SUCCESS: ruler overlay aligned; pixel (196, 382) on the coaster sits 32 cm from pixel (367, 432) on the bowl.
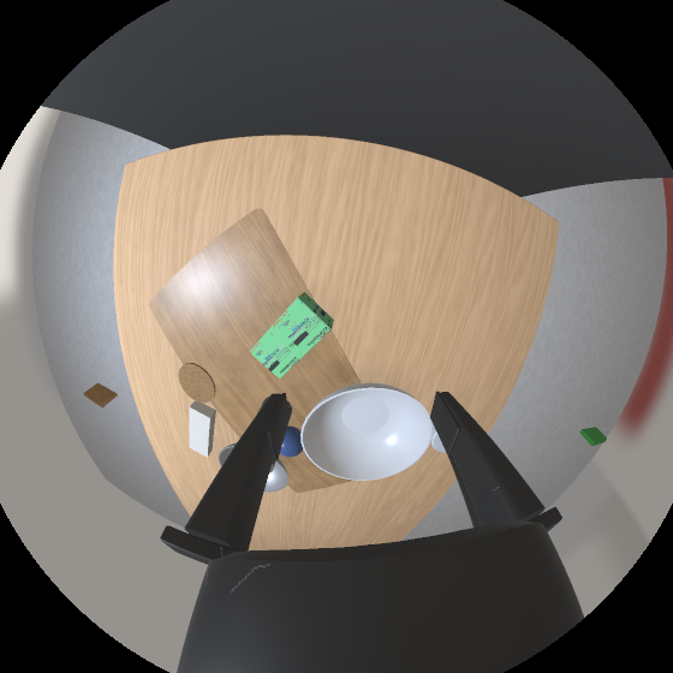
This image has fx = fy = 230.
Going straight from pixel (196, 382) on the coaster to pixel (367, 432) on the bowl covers 32 cm.
